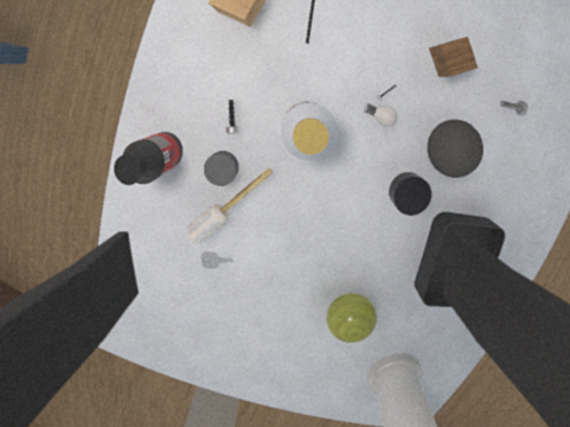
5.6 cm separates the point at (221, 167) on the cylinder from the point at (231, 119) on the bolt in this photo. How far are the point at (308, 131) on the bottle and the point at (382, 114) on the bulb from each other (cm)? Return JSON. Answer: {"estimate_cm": 12.4}
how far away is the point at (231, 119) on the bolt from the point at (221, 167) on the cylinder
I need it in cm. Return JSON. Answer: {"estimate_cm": 5.6}
